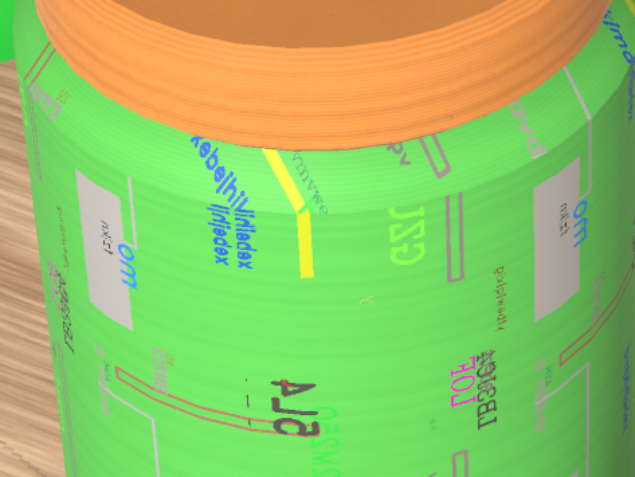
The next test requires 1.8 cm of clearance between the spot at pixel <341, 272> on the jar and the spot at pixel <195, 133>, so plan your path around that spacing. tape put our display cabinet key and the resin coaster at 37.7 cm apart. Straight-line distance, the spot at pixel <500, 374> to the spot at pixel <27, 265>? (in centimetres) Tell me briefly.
18 cm
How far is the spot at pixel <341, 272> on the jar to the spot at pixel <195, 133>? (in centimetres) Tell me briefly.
Around 2.4 cm.
